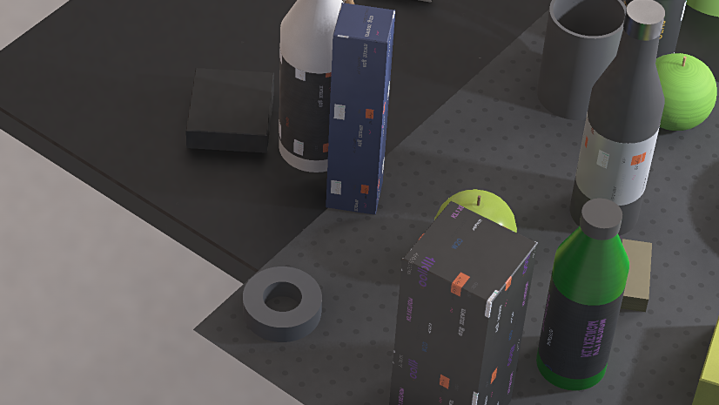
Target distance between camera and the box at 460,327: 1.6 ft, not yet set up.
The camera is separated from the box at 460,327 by 4.3 ft.
